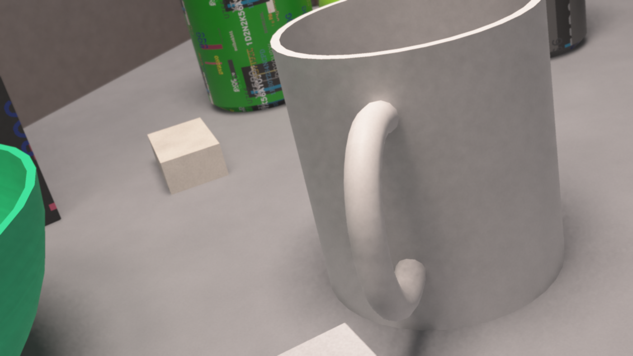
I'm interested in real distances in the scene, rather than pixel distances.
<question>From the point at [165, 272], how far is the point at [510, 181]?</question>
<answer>Around 6.3 inches.</answer>
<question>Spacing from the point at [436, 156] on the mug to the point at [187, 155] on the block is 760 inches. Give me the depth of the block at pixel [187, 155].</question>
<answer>Around 14.6 inches.</answer>
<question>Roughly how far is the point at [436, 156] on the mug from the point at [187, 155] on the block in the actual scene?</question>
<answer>About 7.8 inches, going by the photo. Is 760 inches a typo?</answer>
